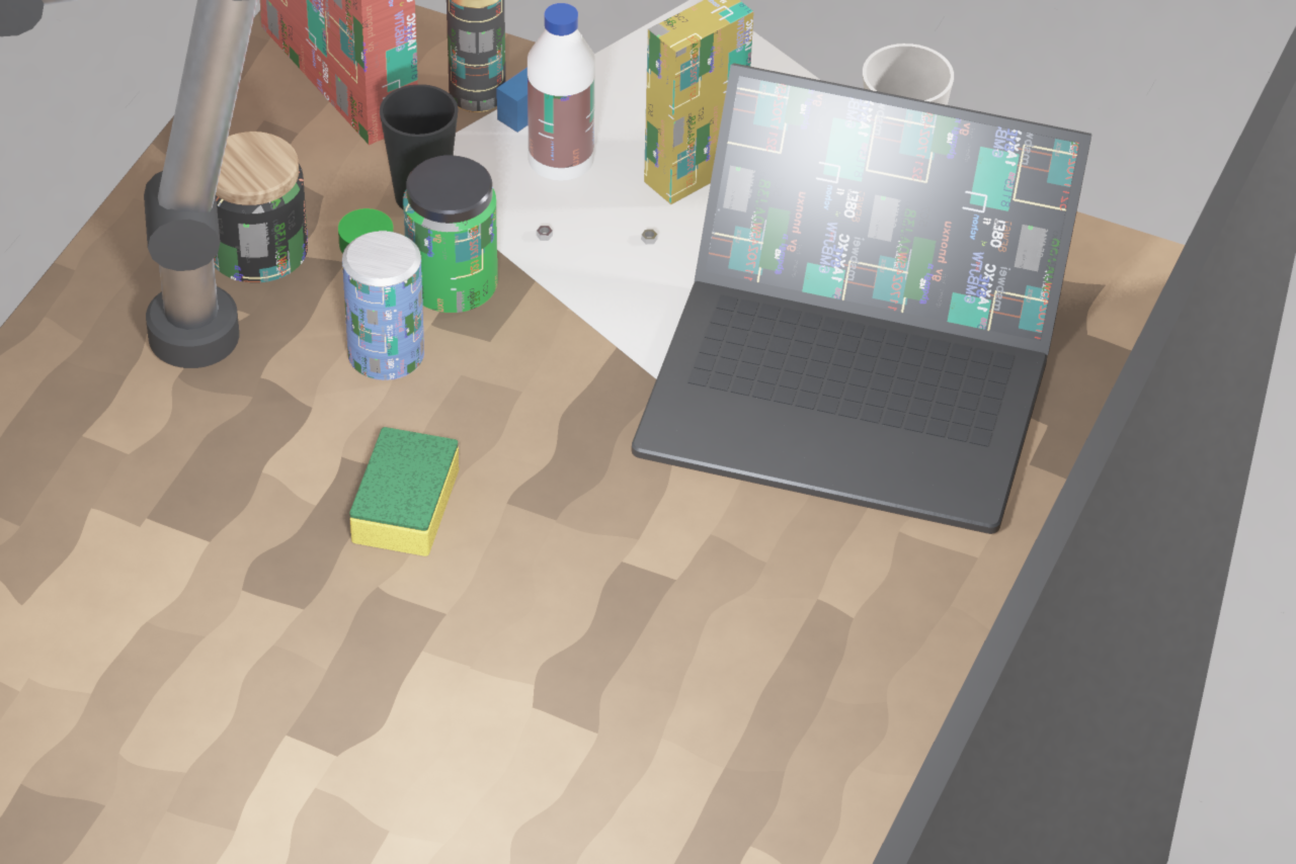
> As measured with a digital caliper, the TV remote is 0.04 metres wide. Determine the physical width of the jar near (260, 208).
0.08 metres
